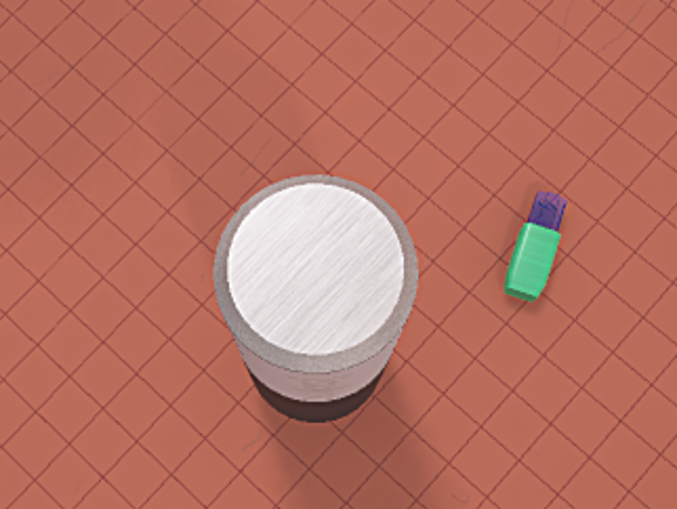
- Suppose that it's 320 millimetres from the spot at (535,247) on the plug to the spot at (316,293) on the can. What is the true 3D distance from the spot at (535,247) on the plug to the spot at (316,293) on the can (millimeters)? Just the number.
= 320
